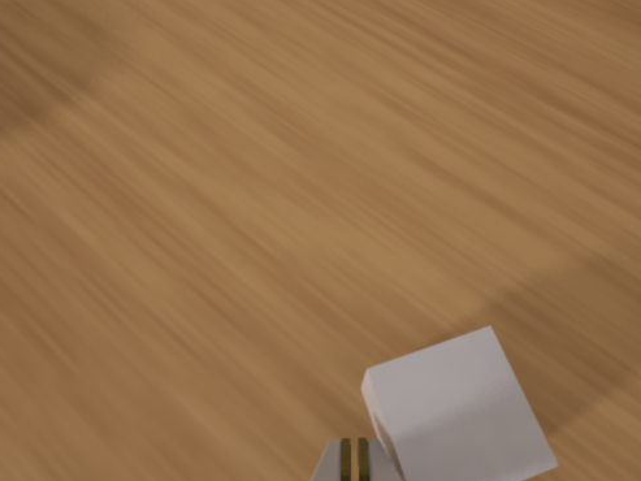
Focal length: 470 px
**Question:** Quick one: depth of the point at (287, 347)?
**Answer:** 16.6 centimeters

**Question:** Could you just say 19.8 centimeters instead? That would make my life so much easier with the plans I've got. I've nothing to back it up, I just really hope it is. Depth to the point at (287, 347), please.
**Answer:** 16.6 centimeters

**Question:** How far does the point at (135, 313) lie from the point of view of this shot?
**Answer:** 17.3 centimeters

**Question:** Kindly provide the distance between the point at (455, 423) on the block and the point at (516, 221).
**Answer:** 9.5 centimeters

